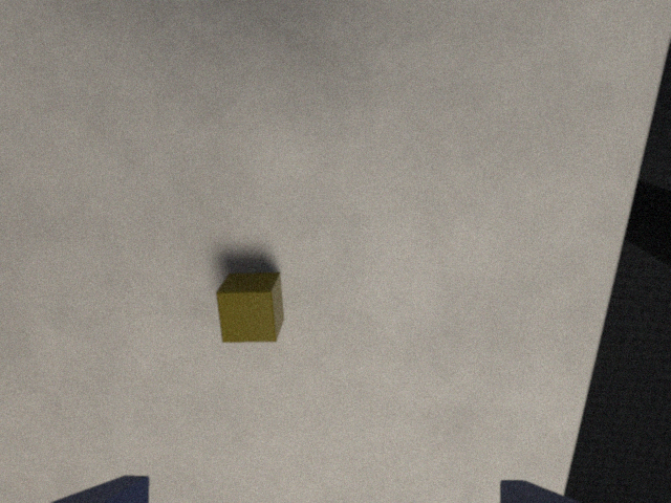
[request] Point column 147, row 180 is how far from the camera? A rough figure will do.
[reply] 29 cm
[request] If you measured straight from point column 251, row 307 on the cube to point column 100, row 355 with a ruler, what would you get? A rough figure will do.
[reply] 12 cm
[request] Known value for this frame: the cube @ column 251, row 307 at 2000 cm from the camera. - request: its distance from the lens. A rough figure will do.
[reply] 2000 cm can't be right. It looks like about 28 cm.
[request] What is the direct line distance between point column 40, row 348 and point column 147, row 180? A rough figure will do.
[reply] 13 cm
